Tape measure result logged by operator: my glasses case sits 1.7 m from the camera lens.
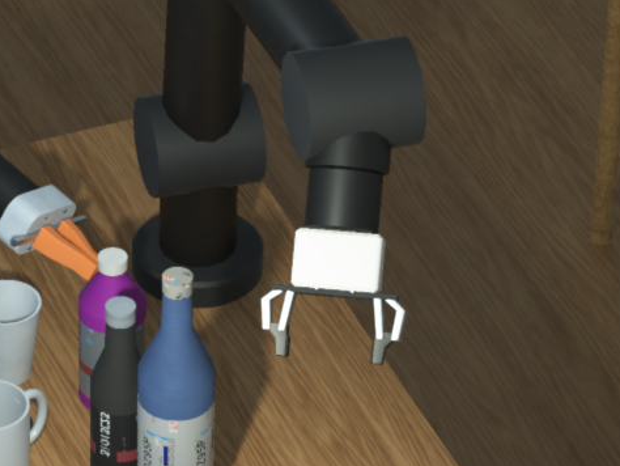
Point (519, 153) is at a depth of 6.6 m.
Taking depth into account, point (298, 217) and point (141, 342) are 1.4 m apart.
